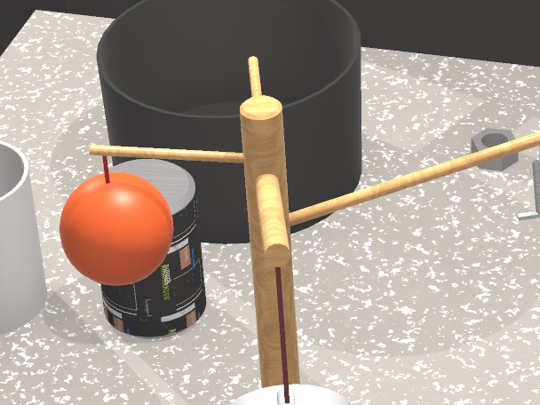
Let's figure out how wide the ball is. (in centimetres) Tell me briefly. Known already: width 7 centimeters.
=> 7 centimeters
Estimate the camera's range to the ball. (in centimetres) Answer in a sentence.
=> The camera is 136 centimeters from the ball.
